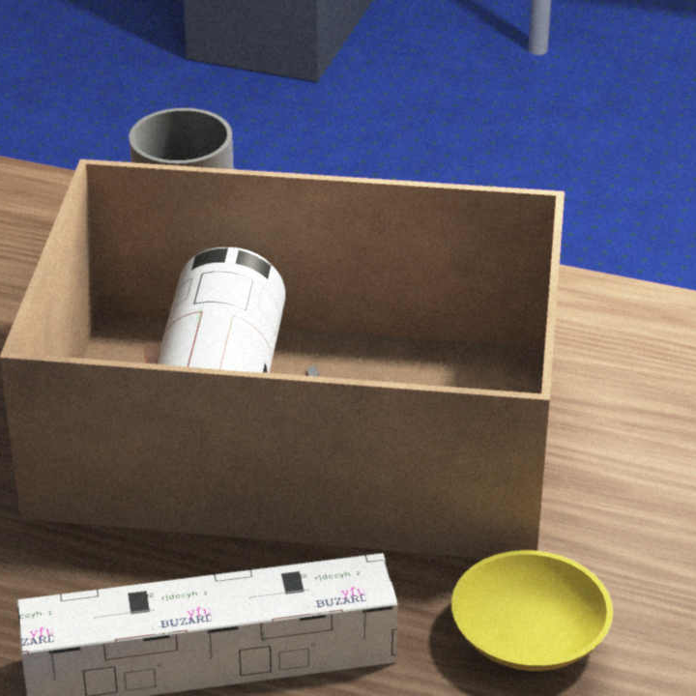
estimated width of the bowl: 8.6 cm
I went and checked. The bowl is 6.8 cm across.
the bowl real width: 6.8 cm
